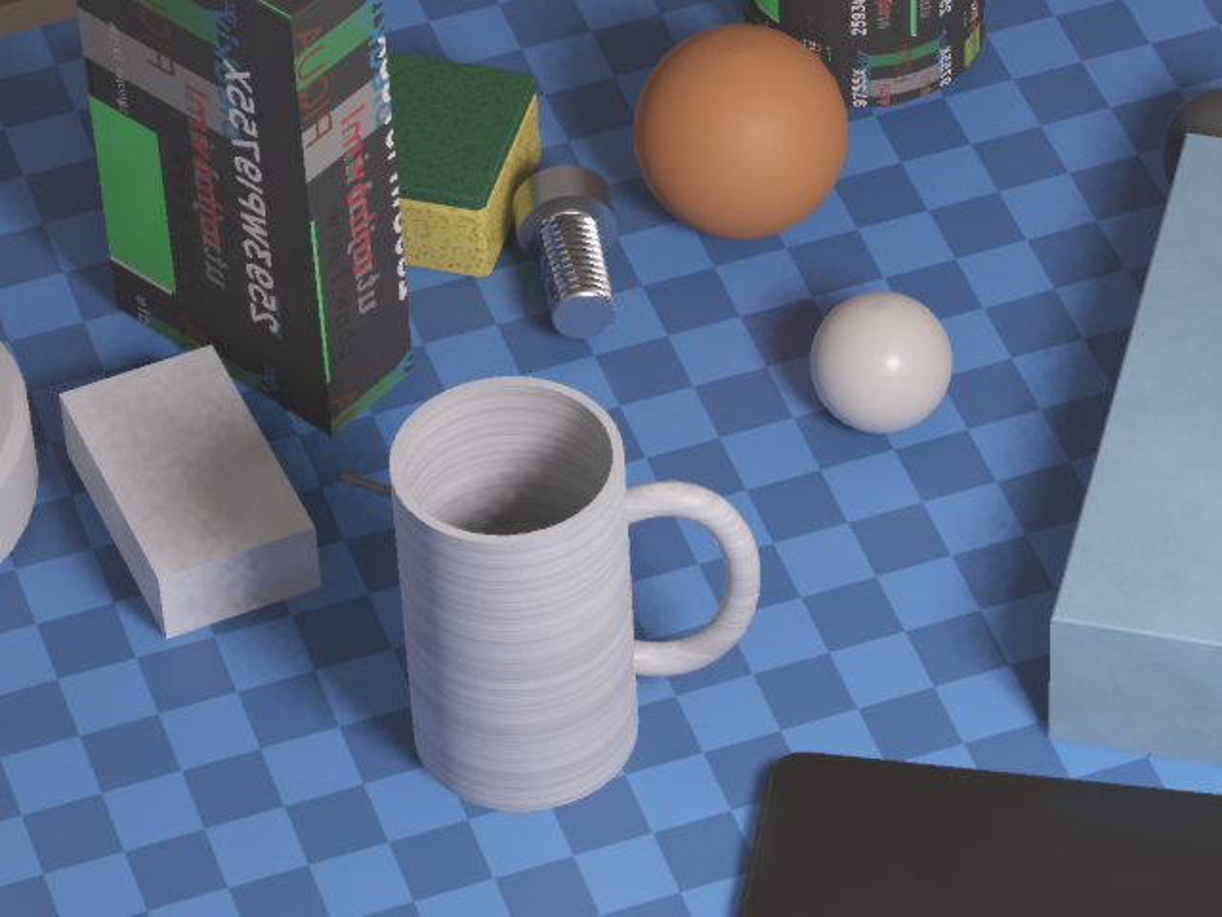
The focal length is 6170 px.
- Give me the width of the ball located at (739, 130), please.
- 7 cm
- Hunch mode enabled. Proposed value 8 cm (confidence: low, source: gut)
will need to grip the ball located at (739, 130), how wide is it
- 7 cm
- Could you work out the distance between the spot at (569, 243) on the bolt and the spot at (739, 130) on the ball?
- 6 cm
